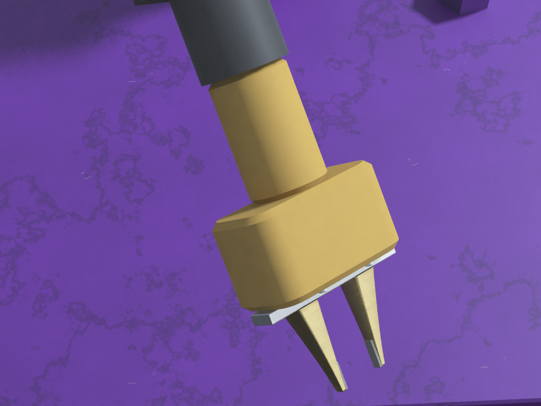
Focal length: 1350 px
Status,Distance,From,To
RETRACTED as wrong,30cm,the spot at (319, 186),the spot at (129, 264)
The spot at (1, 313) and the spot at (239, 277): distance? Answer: 27cm
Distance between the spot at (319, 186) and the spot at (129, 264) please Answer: 26cm
